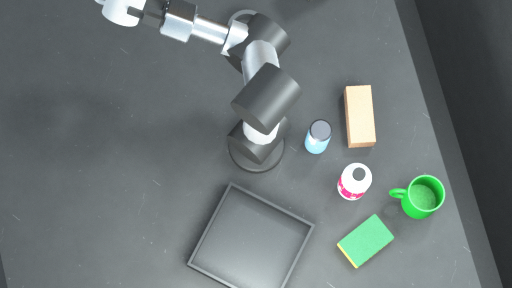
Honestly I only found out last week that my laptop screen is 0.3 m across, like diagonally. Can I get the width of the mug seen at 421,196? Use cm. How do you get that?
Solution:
Depth: about 287.4 cm
Edges: (403, 208), (437, 179)
Span in pixels = sqrt((437 - 403)^2 + (208 - 179)^2) = 45 px
Focal length: about 1240 px
Actual span = depth * span in pixels / focal length = 287.4 * 45 / 1240 = 10.4 cm
